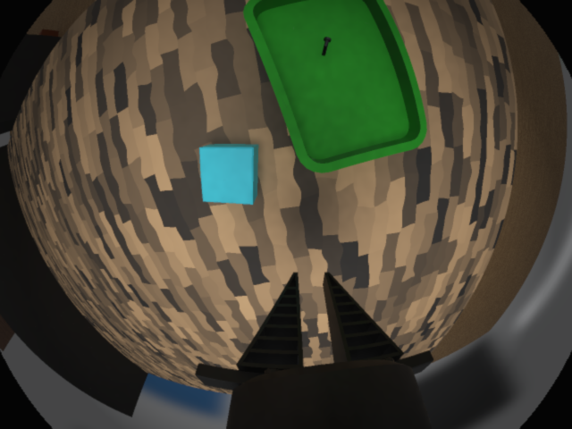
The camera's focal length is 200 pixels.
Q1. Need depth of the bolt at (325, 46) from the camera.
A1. 10.6 cm

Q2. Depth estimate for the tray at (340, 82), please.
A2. 12.2 cm

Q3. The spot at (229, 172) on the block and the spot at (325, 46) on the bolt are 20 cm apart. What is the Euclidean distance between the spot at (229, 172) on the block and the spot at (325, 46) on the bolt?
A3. 20 cm

